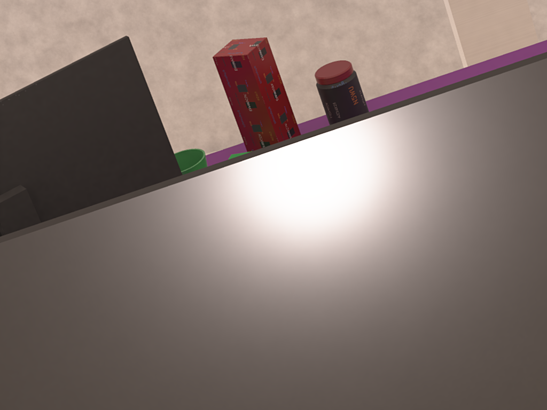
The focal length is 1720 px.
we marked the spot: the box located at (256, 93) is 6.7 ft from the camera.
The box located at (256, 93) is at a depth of 6.7 ft.
